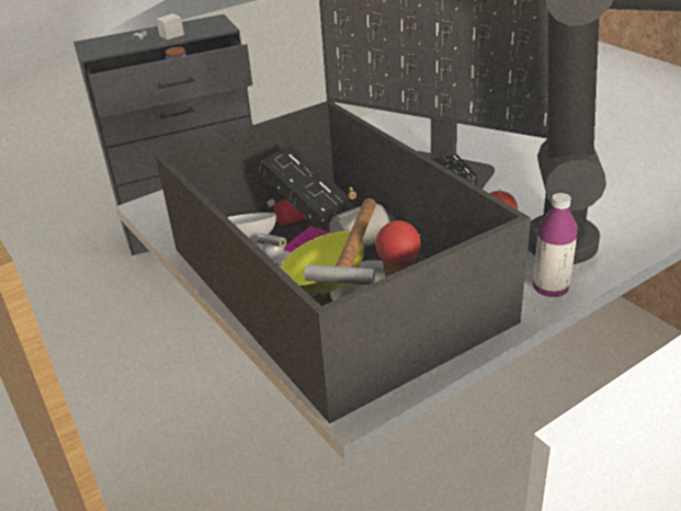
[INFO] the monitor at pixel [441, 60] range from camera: 1.641 meters
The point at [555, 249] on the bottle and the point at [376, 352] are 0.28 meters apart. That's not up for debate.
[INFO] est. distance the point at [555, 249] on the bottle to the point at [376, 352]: 0.28 meters
